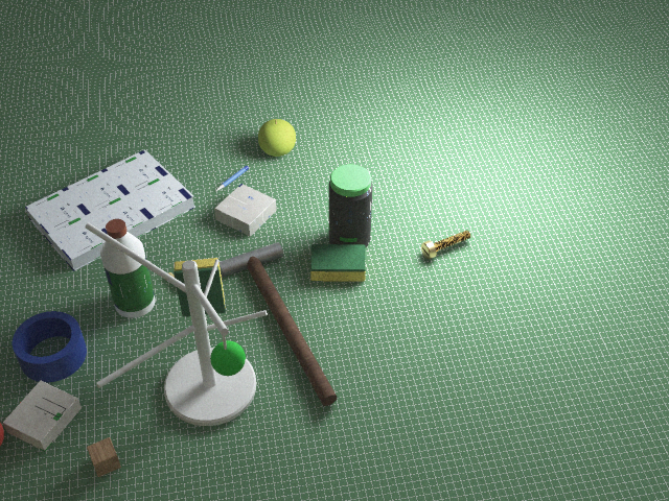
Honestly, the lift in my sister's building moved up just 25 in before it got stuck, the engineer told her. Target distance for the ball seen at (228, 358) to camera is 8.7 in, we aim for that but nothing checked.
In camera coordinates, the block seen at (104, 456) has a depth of 48.6 in.
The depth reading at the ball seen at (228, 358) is 42.1 in.
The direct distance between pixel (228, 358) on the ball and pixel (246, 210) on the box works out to 21.6 in.
